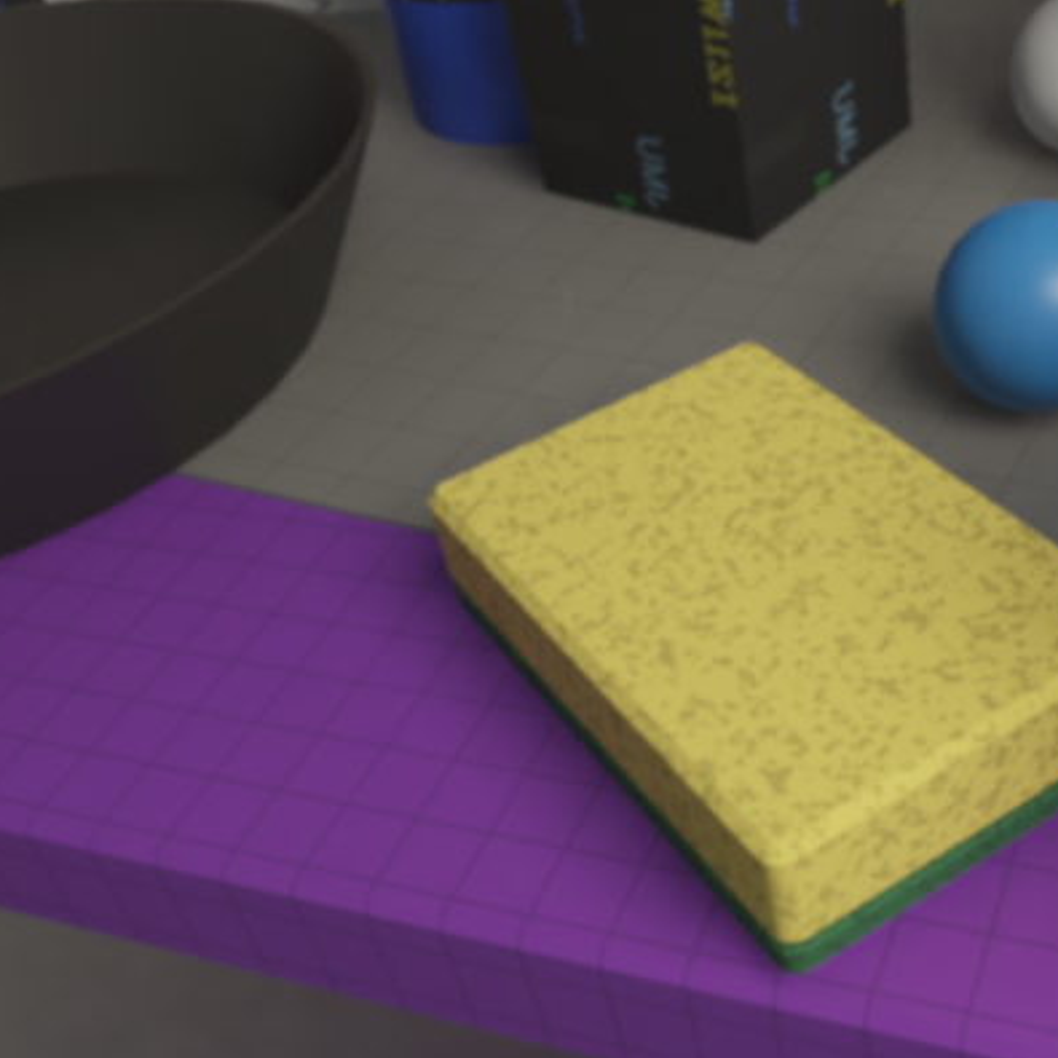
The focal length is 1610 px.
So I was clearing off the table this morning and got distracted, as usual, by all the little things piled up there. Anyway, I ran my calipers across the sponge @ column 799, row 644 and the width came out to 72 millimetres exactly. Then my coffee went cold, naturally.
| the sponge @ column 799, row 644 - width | 72 millimetres. |
